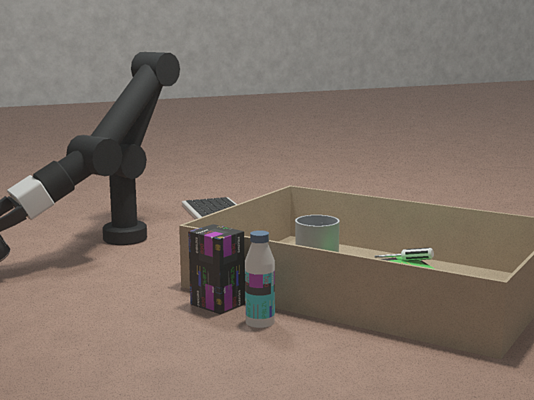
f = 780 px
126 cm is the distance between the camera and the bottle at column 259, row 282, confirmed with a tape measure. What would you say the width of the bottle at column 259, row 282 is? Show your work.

Distance from the camera = 126.0 cm (your figure)
Endpoints: (245, 279), (274, 279)
Apparent span = 274 - 245 = 29 px
Real span = distance from the camera * apparent span / focal length = 126.0 * 29 / 780 = 4.7 cm
